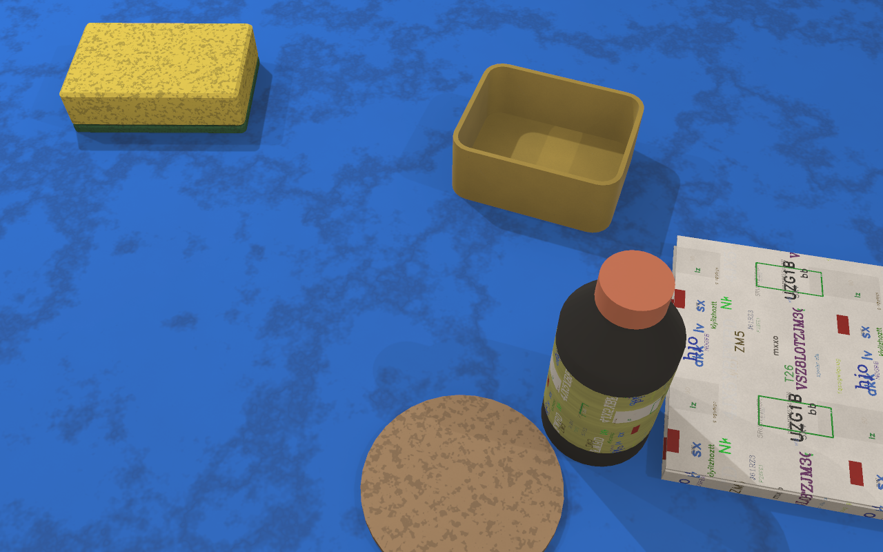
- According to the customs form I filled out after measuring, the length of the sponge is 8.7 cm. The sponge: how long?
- 8.7 cm
